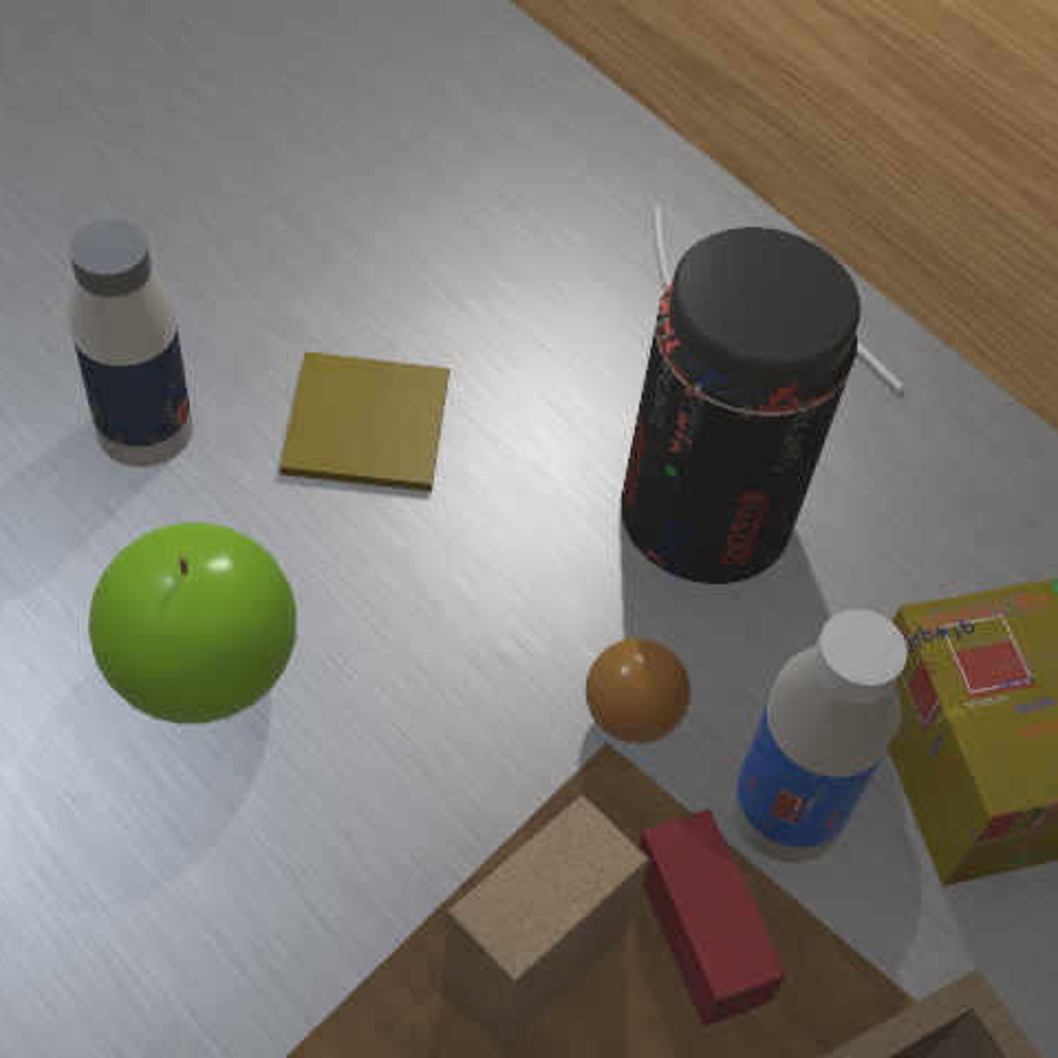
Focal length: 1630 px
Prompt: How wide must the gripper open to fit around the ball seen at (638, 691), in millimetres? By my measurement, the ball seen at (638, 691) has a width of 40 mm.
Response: 40 mm

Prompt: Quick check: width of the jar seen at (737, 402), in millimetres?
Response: approximately 74 mm

